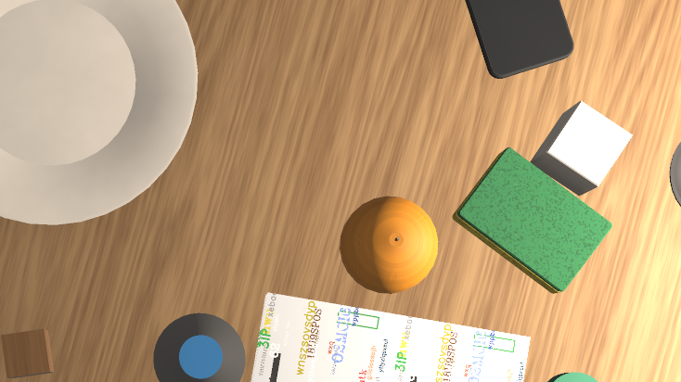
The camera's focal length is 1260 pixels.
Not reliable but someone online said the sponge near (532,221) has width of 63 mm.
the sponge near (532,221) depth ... 1030 mm.
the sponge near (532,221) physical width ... 74 mm.
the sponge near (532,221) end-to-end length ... 109 mm.
